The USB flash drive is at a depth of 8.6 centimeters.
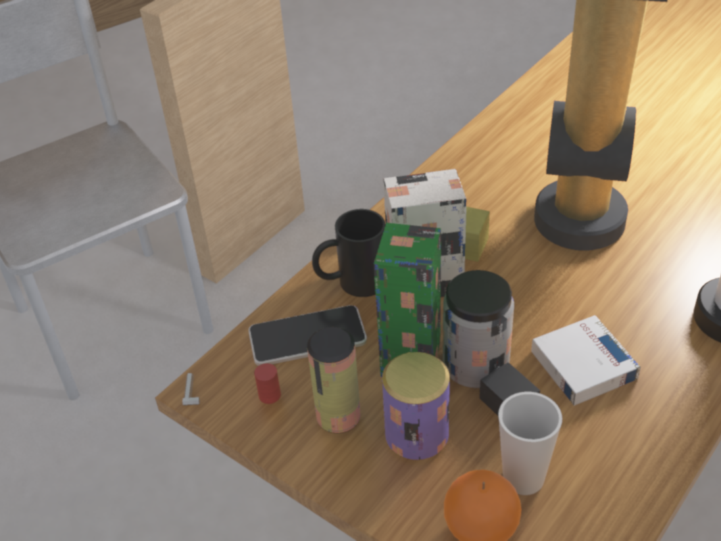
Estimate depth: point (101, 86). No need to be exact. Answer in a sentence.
Point (101, 86) is at a depth of 243 centimeters.

